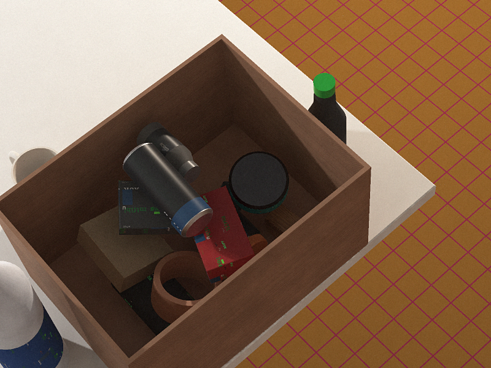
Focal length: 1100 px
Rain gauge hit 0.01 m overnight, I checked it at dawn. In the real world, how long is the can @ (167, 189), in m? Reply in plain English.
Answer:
I make the can @ (167, 189) about 0.14 m.
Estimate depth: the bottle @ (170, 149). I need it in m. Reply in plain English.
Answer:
I'd say 1.5 m.
